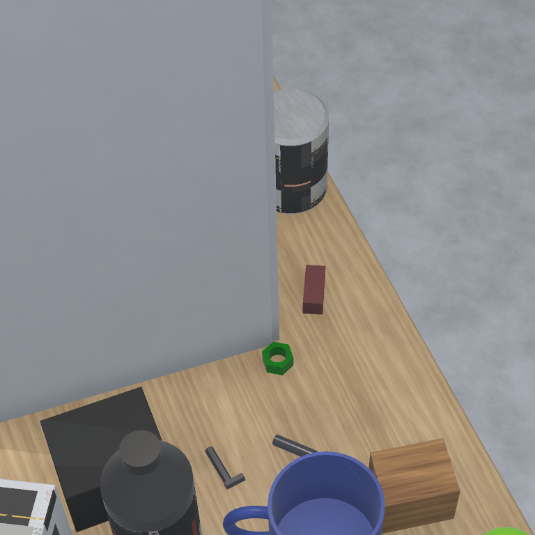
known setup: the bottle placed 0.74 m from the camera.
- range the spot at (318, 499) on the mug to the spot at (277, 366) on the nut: 0.108 m
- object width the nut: 0.022 m
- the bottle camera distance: 0.74 m
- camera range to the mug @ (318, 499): 0.859 m
